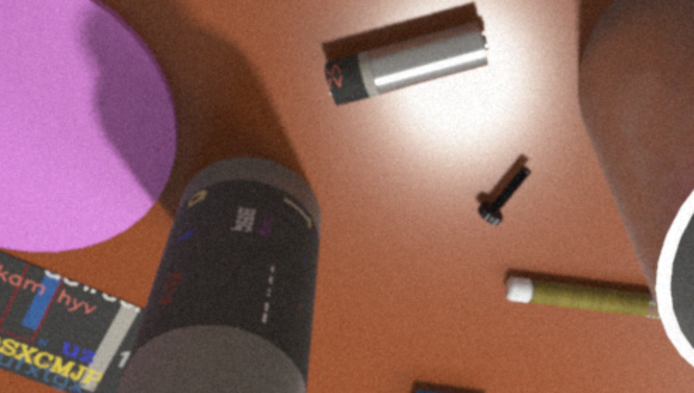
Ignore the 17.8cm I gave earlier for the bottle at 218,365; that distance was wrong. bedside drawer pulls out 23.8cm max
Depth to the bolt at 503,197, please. 31.9cm
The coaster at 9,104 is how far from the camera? 30.9cm
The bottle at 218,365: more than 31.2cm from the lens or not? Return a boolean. false
